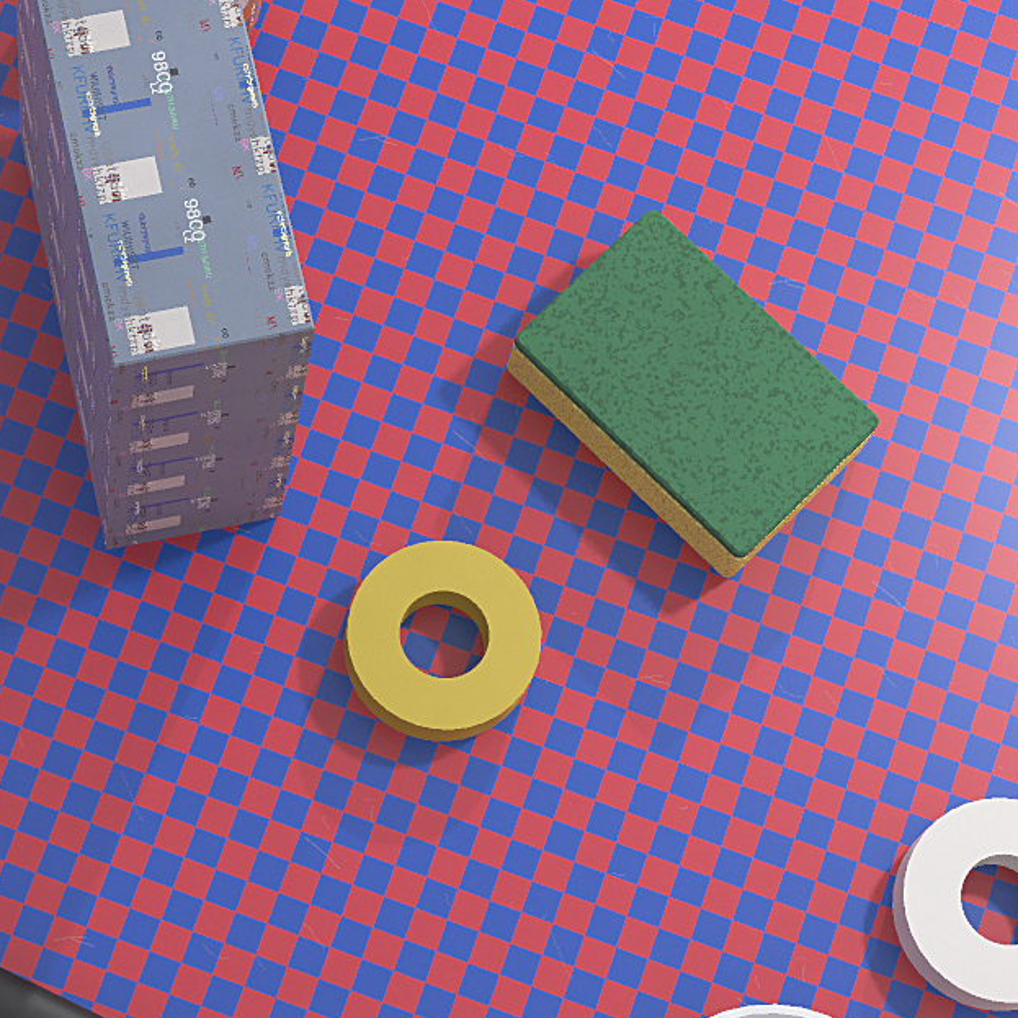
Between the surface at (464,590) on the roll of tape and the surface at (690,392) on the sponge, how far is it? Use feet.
around 0.4 ft
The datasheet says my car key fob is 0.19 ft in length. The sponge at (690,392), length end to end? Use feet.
around 0.4 ft
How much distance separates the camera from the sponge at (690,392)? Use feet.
around 4.5 ft
